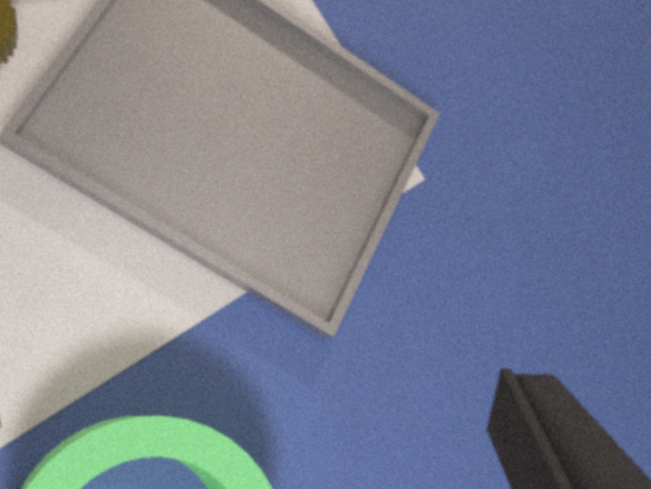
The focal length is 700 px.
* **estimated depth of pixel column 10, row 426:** 0.28 m
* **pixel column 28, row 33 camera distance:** 0.32 m
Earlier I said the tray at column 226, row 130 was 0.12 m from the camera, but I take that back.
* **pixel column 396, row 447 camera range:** 0.35 m
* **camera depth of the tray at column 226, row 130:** 0.35 m
